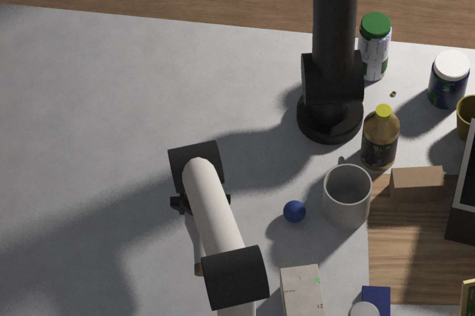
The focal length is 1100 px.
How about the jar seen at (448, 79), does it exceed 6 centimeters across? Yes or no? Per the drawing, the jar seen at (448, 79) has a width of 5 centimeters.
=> No
